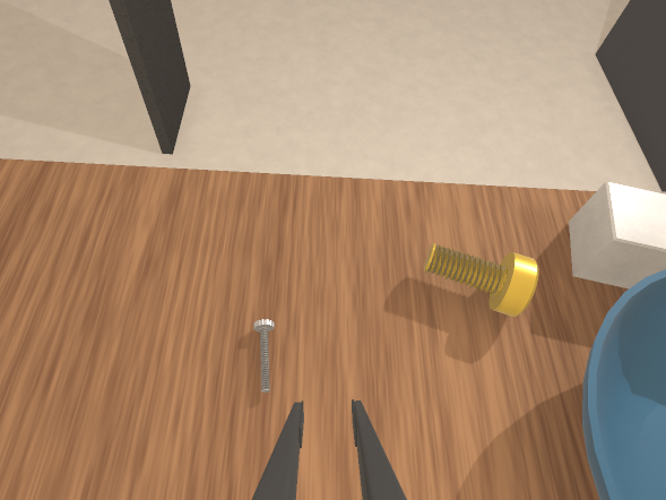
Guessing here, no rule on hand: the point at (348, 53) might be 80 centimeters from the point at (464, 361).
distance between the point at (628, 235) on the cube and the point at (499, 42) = 205 centimeters
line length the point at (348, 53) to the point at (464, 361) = 184 centimeters
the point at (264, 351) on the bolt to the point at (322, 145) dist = 141 centimeters
